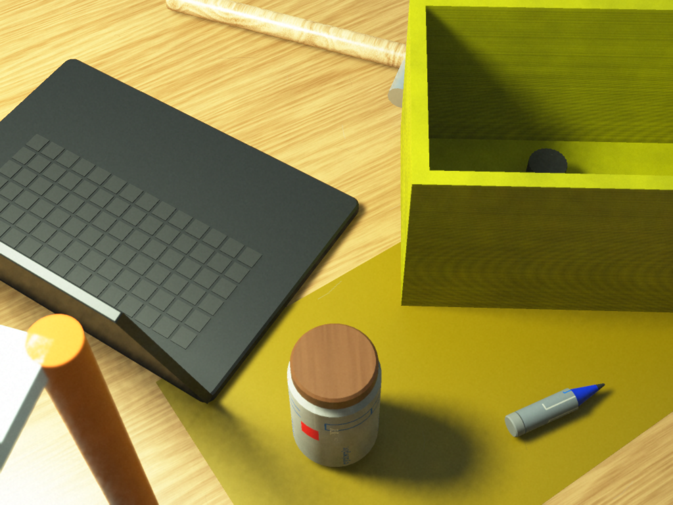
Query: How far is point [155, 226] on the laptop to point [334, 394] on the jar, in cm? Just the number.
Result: 29
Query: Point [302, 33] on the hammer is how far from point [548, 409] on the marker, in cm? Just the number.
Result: 46.5
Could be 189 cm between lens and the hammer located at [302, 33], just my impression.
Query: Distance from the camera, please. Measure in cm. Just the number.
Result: 102.4
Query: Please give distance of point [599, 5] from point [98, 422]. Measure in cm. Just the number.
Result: 62.8
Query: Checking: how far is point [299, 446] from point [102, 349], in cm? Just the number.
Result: 19.2
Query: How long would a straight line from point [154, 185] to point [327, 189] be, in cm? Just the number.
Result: 16
